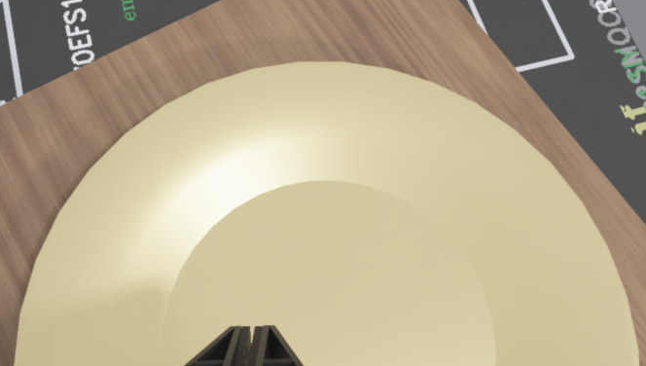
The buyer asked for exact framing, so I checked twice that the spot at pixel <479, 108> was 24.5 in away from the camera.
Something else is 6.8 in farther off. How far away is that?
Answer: 31.3 in
